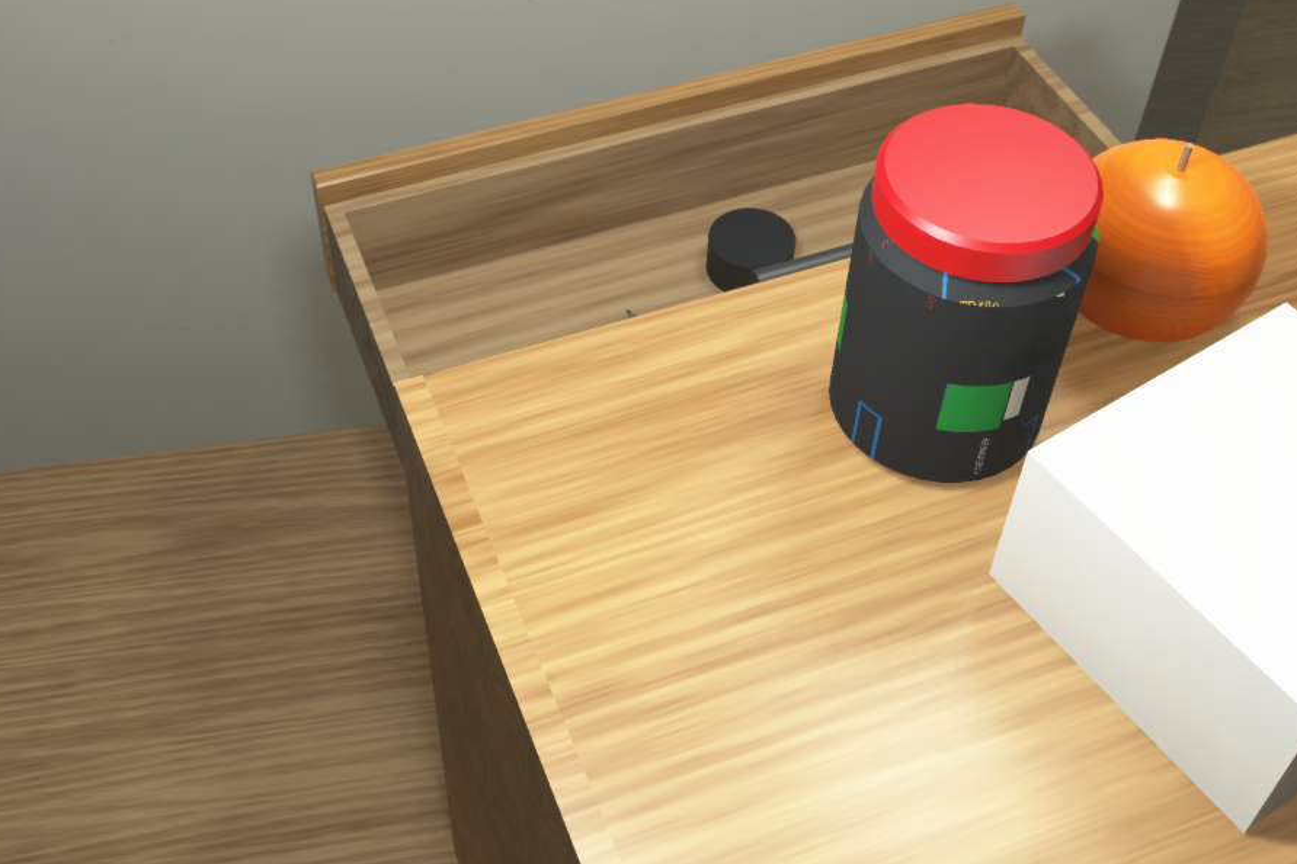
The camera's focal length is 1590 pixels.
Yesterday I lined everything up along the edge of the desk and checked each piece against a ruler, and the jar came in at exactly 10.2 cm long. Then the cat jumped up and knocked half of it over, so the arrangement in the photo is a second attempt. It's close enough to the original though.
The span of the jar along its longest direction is 10.2 cm.
